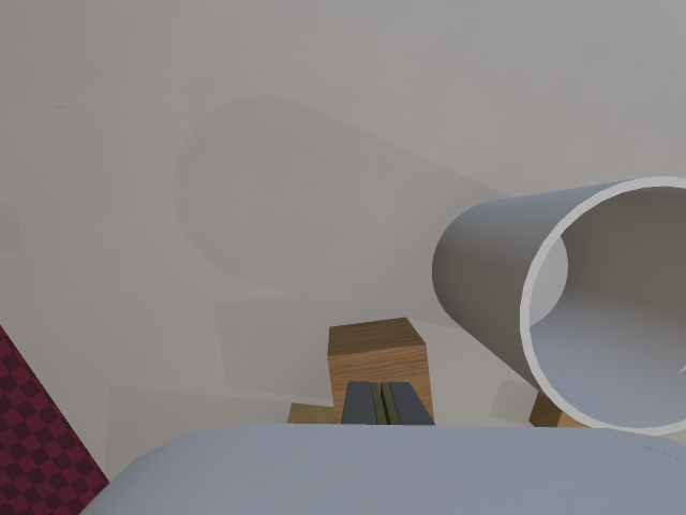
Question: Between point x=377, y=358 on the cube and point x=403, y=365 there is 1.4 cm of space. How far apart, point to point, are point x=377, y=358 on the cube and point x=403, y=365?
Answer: 1.4 cm.

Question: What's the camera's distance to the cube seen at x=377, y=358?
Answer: 17.7 cm.

